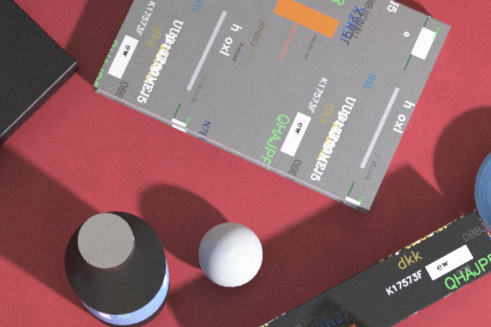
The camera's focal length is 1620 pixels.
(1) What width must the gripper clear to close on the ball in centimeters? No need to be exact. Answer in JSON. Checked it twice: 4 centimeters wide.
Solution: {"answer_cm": 4}
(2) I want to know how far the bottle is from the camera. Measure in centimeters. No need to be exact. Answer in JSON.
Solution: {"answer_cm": 85}
